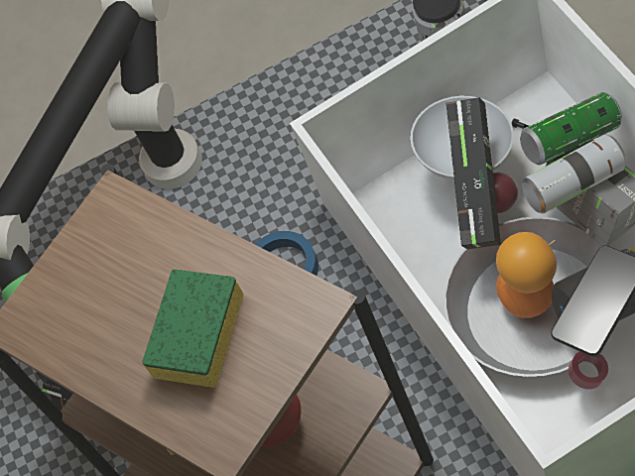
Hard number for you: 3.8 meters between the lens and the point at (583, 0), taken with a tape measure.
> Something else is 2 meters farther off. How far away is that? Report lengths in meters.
5.8 meters
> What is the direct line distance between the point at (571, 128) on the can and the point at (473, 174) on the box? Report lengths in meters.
Approximately 0.17 meters
